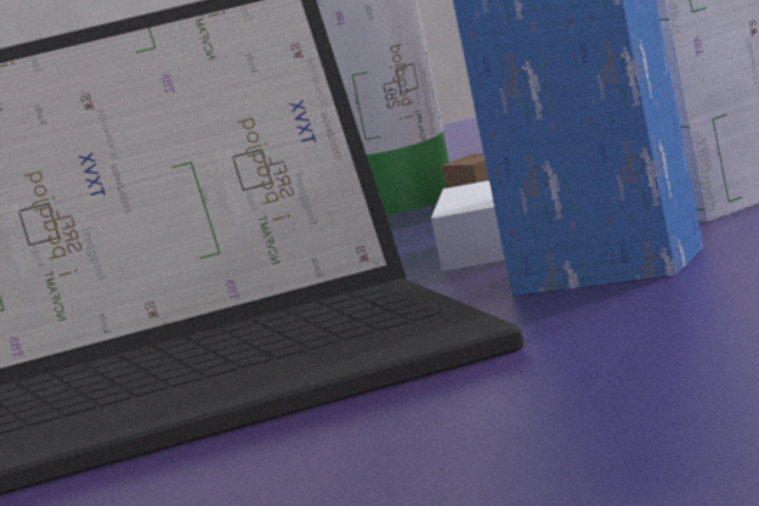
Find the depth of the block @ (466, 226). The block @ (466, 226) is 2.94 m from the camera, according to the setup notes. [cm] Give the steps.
Distance from the camera = 294.0 cm (given)
Answer: 294.0 cm
